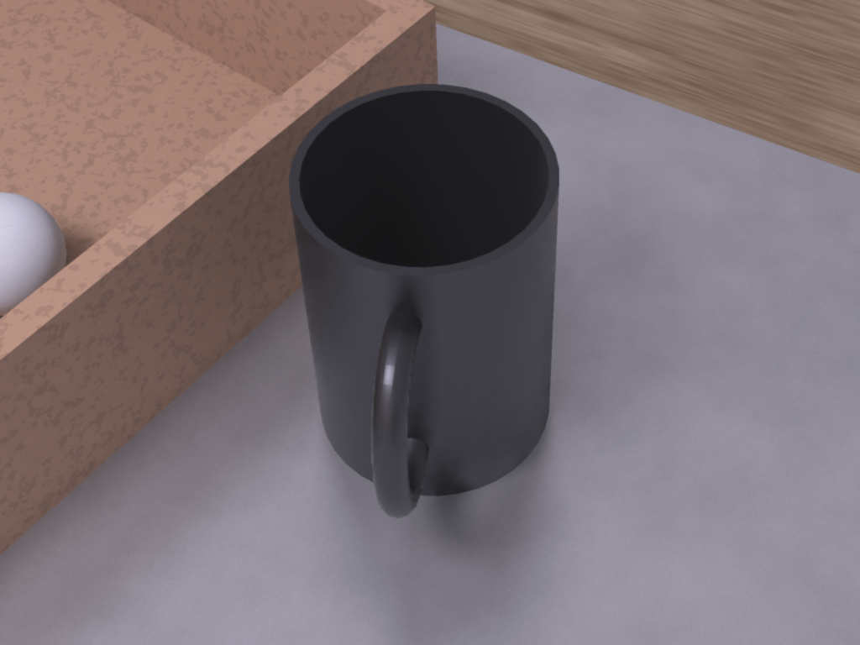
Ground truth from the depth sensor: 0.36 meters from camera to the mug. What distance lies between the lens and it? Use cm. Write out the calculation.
Depth ~ 36.0 cm (your figure)
No estimate is needed, so the answer is 36.0 cm.
